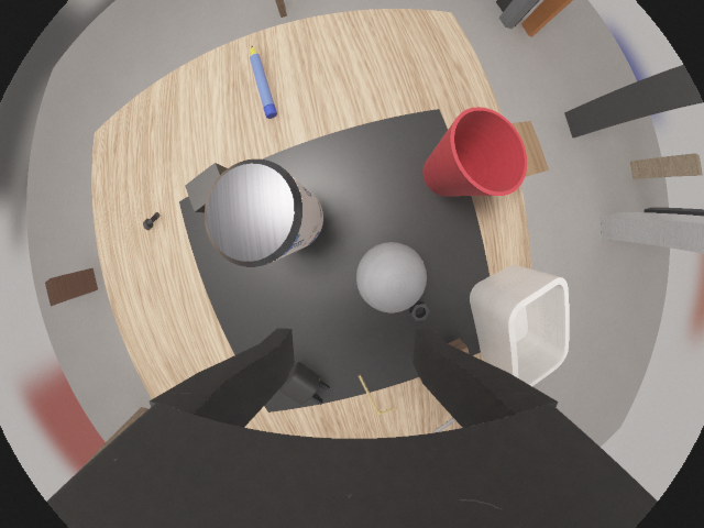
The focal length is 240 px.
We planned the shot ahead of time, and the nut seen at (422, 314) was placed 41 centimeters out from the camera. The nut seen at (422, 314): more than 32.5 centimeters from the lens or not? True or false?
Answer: true
